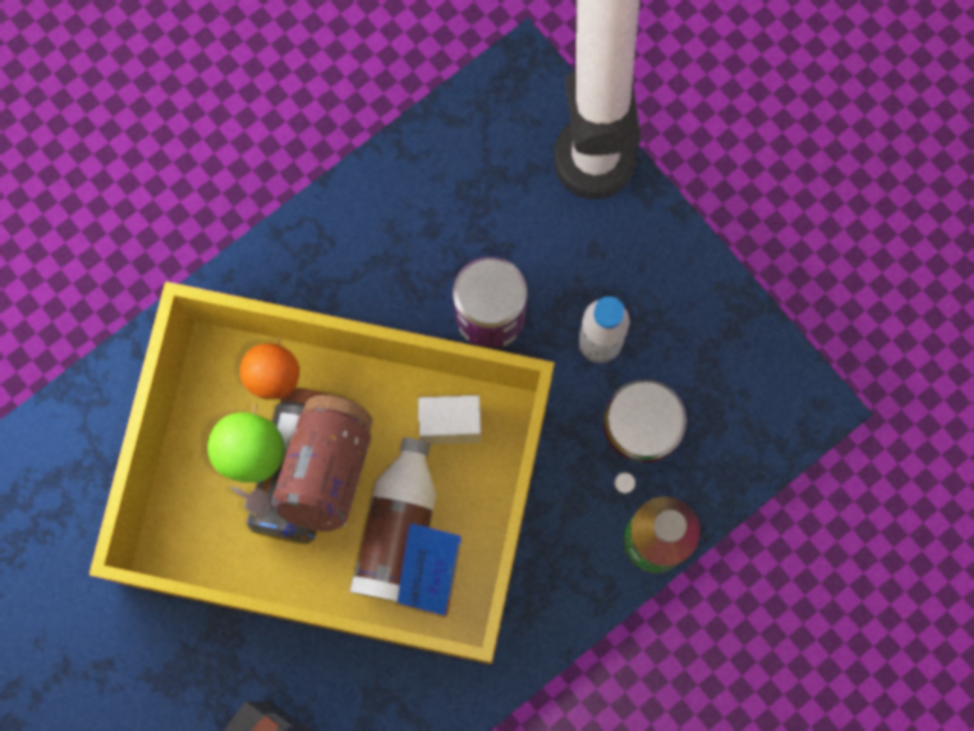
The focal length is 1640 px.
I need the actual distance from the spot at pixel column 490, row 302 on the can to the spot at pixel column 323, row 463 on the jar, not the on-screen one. Around 0.24 m.
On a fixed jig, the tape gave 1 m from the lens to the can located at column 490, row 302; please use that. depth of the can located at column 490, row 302 1 m.
